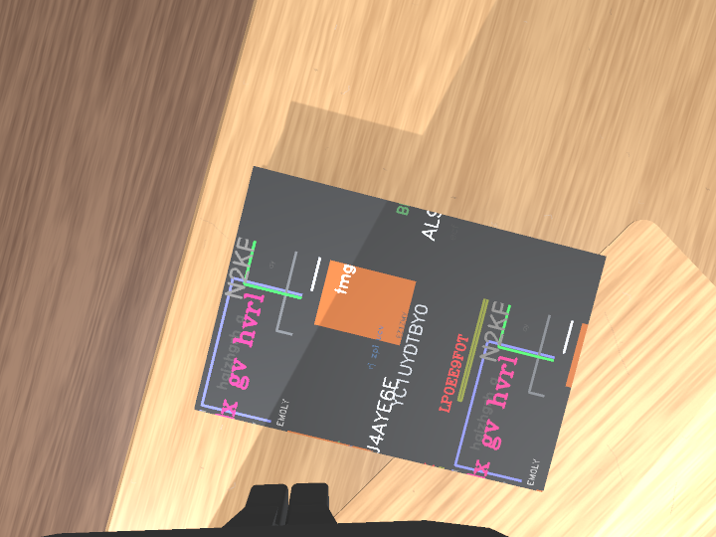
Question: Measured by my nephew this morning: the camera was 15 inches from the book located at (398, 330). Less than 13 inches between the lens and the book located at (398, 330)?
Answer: no

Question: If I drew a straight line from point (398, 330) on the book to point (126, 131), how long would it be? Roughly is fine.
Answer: 45 inches

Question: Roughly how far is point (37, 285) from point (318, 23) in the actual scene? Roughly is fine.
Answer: 46 inches

